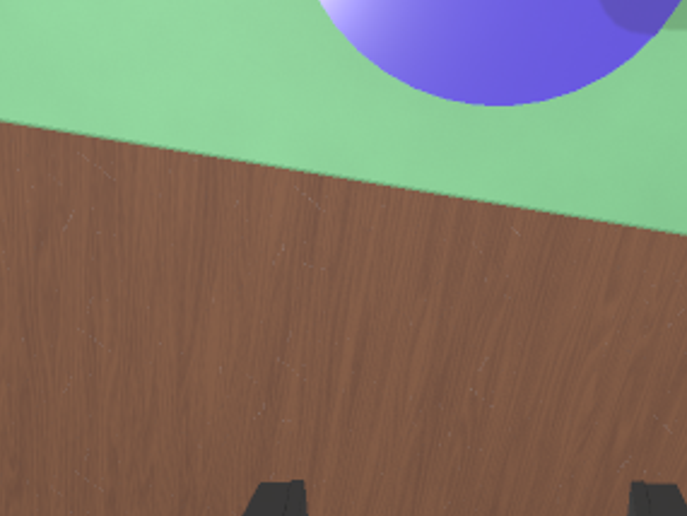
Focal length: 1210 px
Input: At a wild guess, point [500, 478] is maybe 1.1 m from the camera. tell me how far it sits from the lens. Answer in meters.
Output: Around 1.47 m.
